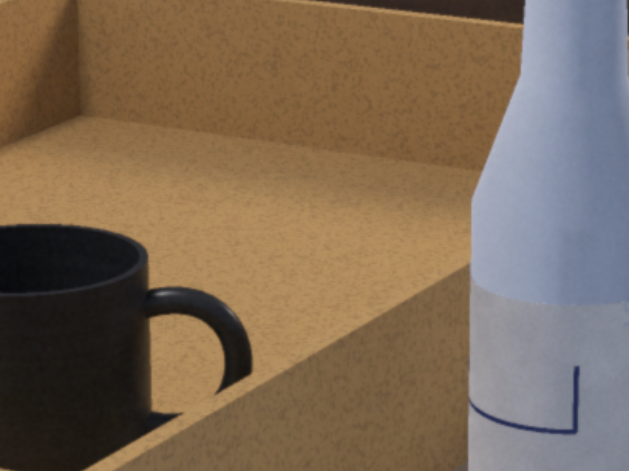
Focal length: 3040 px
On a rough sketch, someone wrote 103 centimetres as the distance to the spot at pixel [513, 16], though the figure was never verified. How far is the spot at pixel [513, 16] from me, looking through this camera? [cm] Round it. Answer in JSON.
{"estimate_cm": 491}
